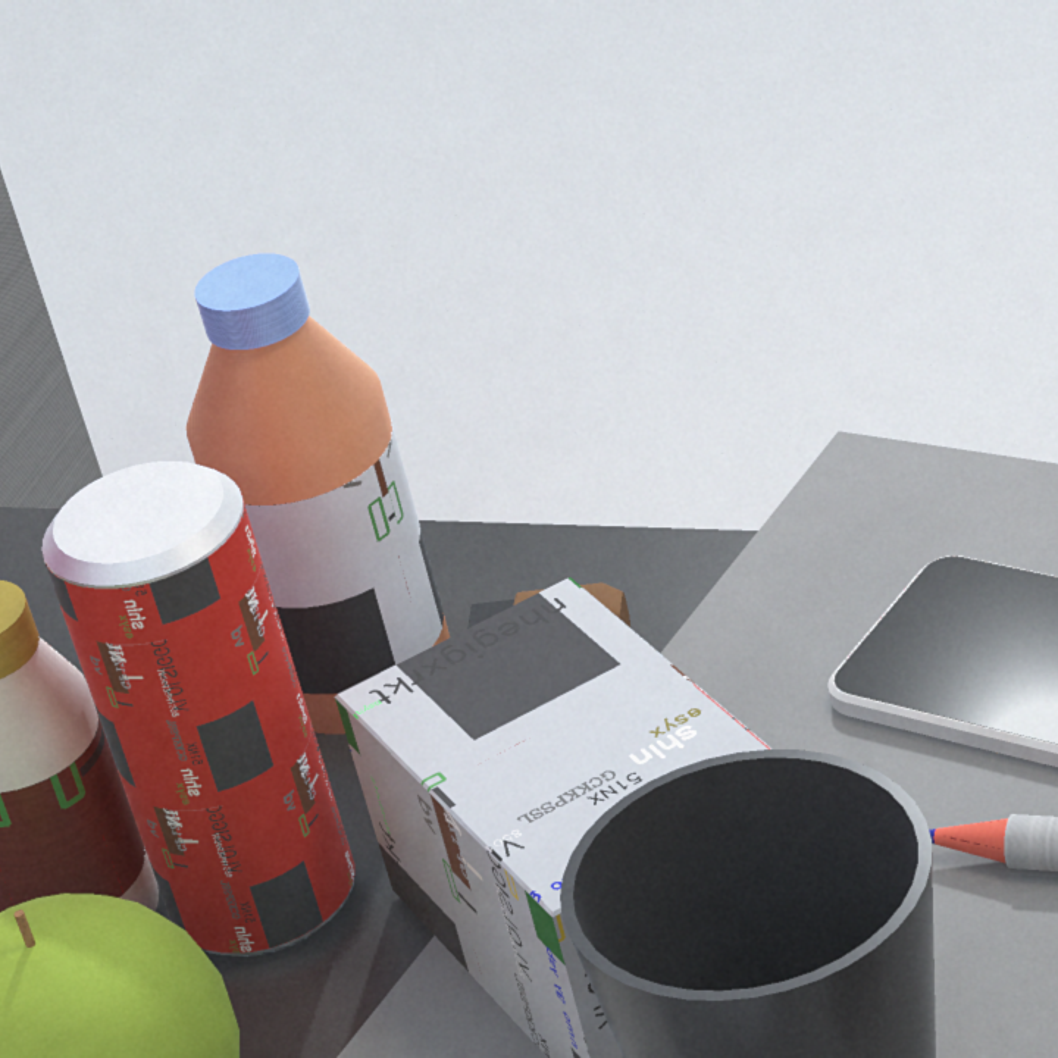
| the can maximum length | 0.14 m |
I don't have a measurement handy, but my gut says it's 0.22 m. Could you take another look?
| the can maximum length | 0.14 m |
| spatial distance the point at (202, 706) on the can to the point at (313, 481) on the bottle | 0.1 m |
